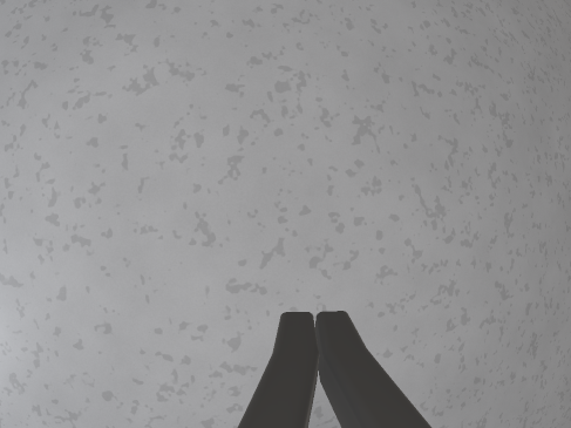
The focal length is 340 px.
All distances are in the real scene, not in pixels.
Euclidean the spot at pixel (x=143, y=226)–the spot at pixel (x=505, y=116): 232 mm
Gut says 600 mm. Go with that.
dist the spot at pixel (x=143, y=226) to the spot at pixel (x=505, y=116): 232 mm
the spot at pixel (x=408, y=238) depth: 171 mm
